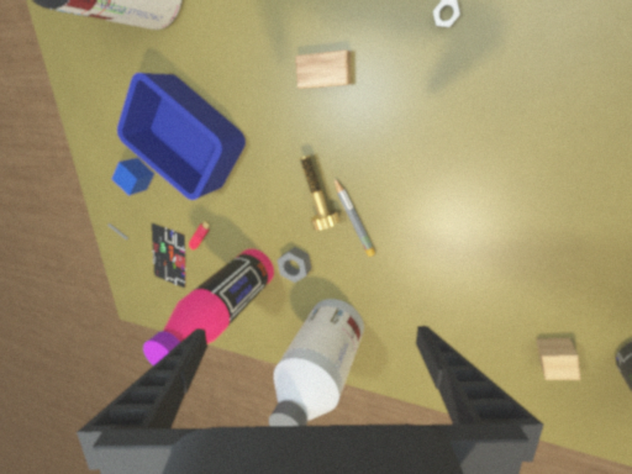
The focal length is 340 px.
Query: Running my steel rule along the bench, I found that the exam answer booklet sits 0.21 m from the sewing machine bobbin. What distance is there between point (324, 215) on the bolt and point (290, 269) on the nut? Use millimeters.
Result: around 88mm
